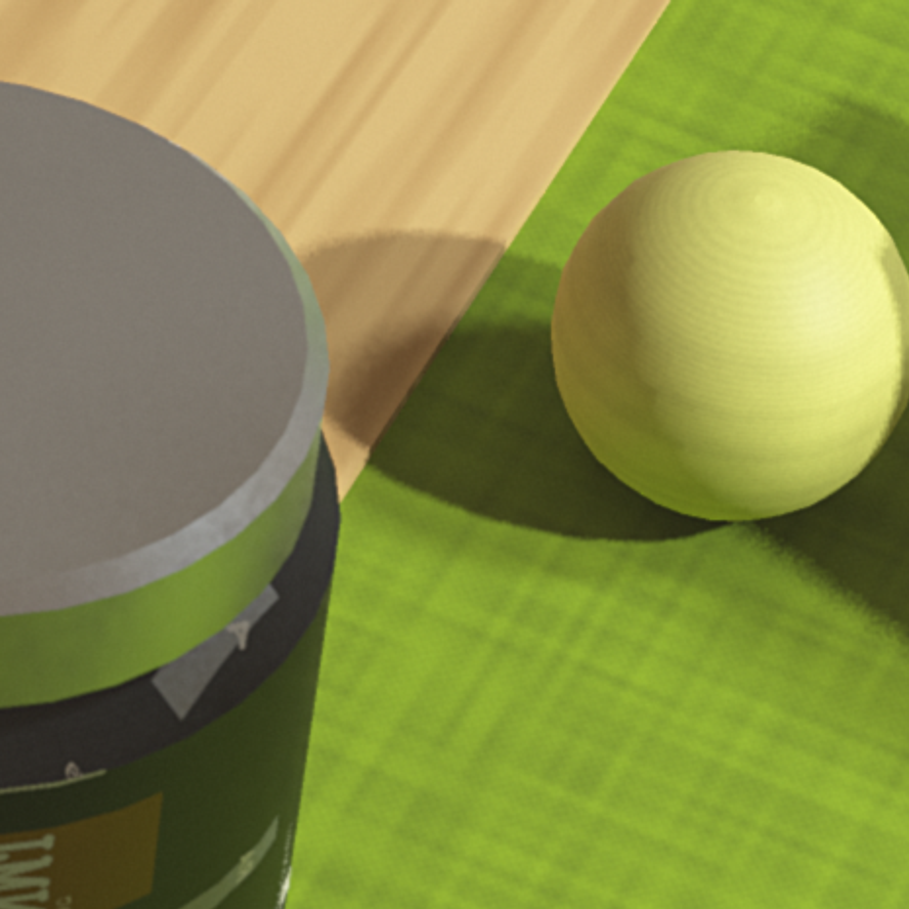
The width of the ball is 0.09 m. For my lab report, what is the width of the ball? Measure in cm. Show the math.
Physical size = 9.0 cm (from the question)
So the width is 9.0 cm.
